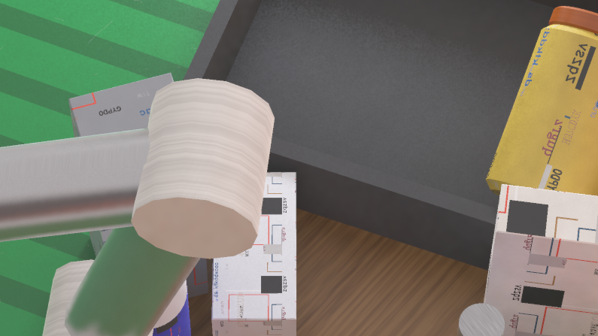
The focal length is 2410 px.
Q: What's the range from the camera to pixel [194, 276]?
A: I'd say 1.81 meters.
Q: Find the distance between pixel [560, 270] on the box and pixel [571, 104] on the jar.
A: approx 0.14 meters
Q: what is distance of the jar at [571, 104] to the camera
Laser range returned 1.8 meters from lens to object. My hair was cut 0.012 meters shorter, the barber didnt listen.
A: The stated value is 1.8 meters.
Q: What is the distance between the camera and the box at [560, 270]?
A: It's 1.72 meters away.
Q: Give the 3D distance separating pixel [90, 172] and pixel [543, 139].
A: Straight line: 0.5 meters.
